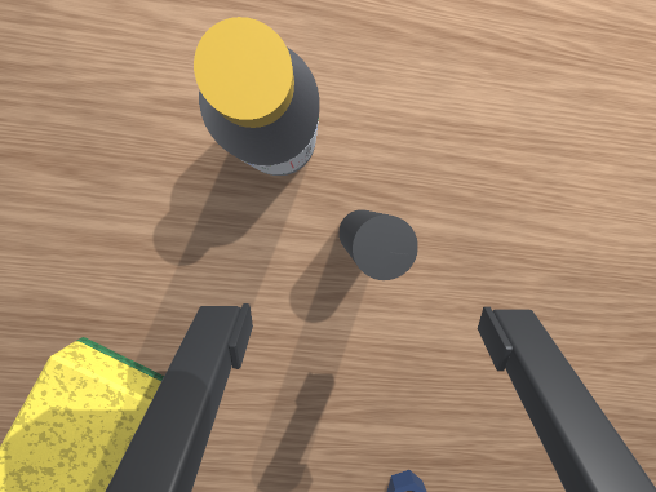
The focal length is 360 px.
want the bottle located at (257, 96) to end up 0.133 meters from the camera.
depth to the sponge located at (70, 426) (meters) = 0.225
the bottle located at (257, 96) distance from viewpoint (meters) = 0.115
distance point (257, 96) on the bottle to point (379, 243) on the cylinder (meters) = 0.085
